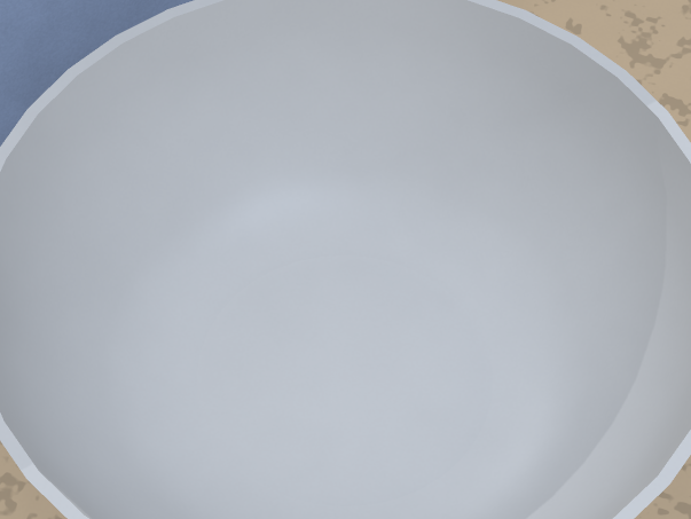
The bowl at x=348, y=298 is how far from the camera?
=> ~51.1 centimeters.
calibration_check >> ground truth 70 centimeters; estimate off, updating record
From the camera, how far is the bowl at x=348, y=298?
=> 70 centimeters.
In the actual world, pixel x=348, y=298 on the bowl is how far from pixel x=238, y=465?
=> ~7.3 centimeters.
